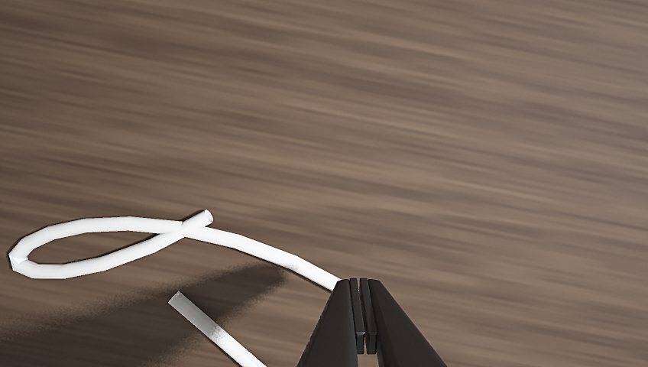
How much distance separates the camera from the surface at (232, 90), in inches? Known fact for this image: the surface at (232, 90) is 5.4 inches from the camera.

5.4 inches

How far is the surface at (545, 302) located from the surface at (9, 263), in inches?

Approximately 8.8 inches

